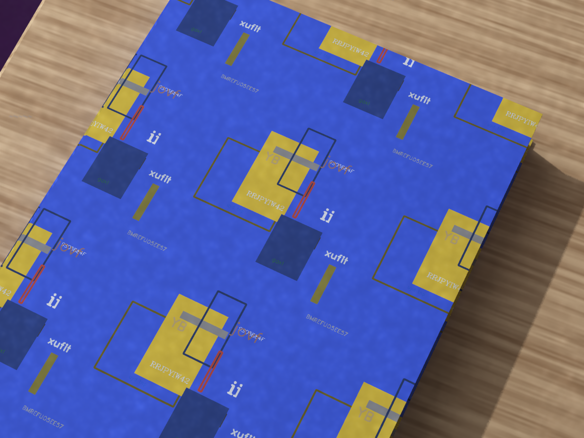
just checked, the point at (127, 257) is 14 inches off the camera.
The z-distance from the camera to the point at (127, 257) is 14 inches.
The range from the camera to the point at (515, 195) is 15 inches.
